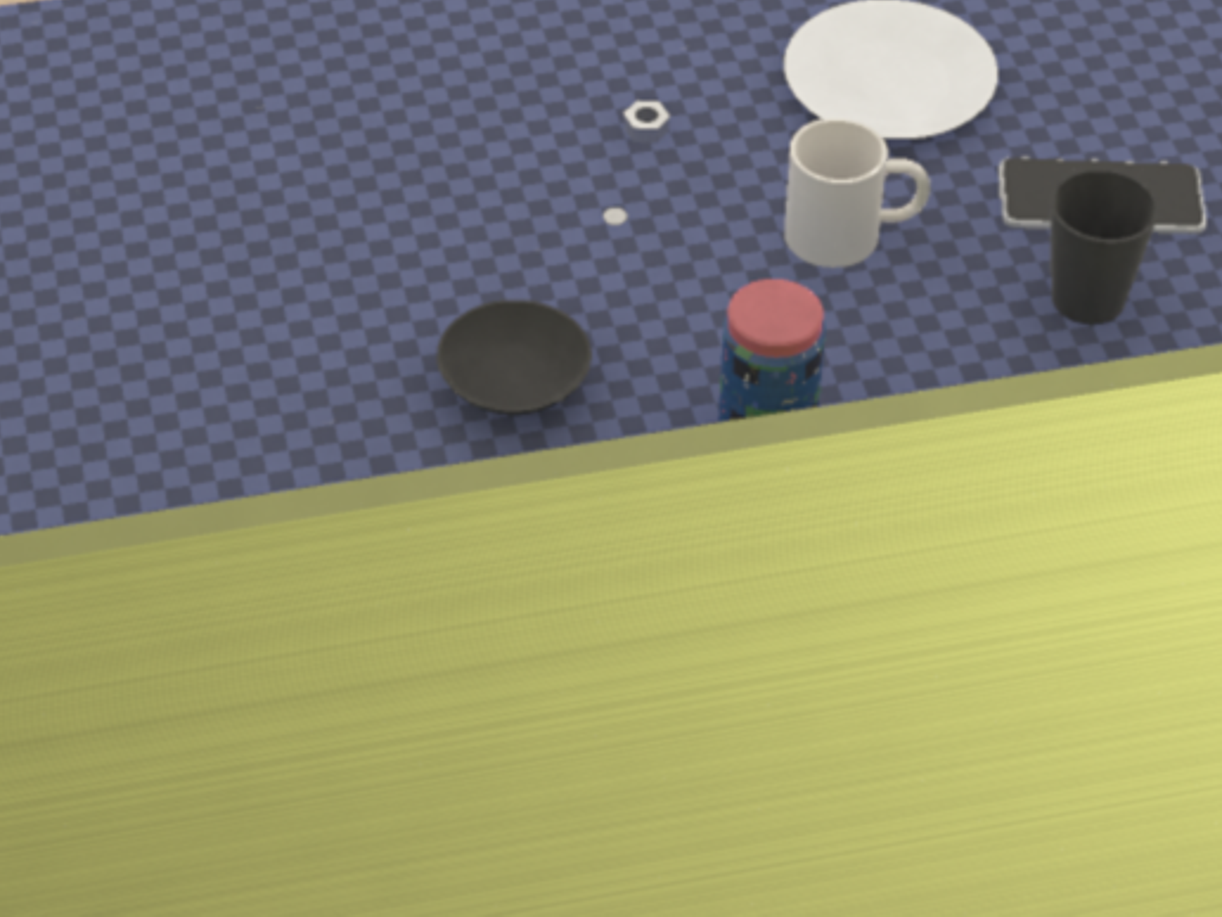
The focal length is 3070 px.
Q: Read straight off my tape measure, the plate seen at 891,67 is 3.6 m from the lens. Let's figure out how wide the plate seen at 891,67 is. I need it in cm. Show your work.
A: Depth ≈ 360.0 cm (your figure)
Opposite edges: (787, 68), (995, 68)
Apparent size = 995 - 787 = 208 px
True size = depth × apparent size / focal length = 360.0 × 208 / 3070 = 24.4 cm
